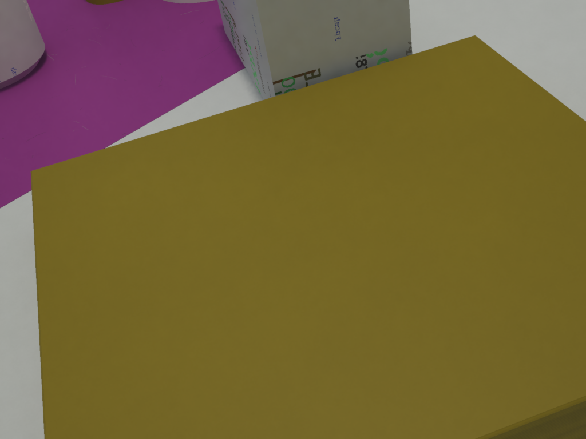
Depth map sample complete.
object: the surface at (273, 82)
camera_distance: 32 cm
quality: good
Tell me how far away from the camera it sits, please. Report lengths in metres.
0.32 m.
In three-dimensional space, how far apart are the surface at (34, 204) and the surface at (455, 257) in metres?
0.163 m.
